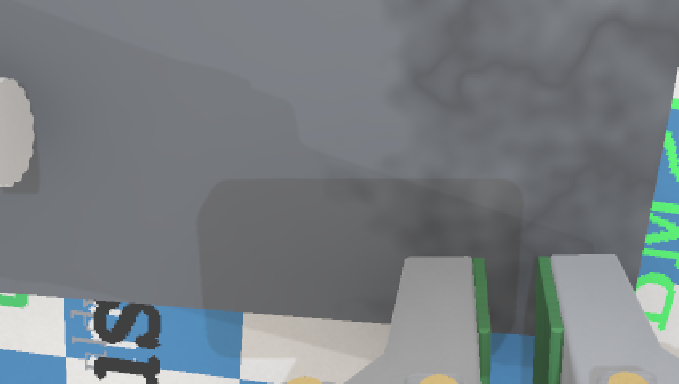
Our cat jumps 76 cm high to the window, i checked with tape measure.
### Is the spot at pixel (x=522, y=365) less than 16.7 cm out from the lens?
yep

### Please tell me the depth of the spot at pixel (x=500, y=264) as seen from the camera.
Around 13.3 cm.

